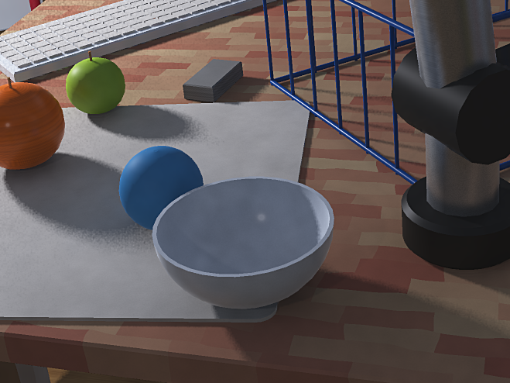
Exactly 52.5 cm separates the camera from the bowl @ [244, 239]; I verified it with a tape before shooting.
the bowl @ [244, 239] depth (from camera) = 52.5 cm.
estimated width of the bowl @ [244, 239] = 8.9 cm.
